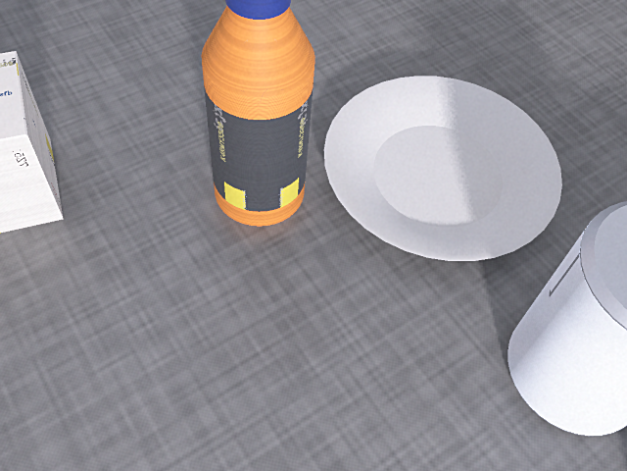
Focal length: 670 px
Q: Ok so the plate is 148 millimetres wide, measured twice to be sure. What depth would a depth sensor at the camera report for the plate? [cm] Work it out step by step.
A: Real span ~ 14.8 cm (your figure)
Edge pixels: (331, 123), (554, 213)
Span in the image = sqrt((554 - 331)**2 + (213 - 123)**2) = 240 px
Depth = focal length * real span / span in the image = 670 * 14.8 / 240 = 41.3 cm
